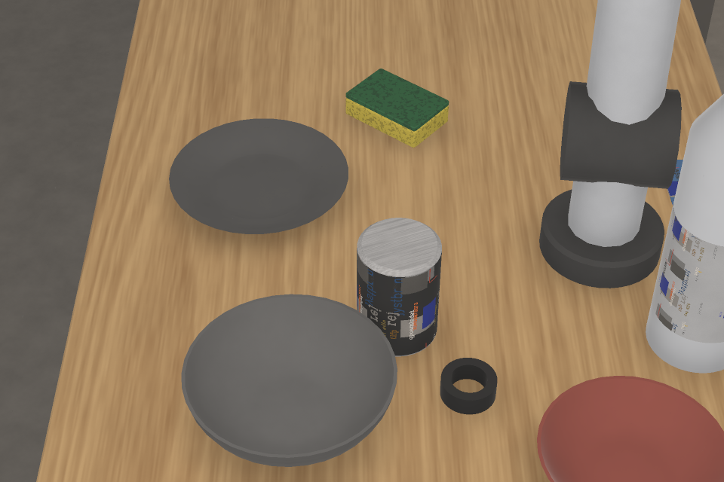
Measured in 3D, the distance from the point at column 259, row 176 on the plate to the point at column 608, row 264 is 38 cm.
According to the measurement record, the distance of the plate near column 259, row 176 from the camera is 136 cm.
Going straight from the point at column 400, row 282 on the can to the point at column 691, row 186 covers 25 cm.
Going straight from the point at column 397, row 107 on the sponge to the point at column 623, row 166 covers 32 cm.
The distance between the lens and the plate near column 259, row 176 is 136 cm.
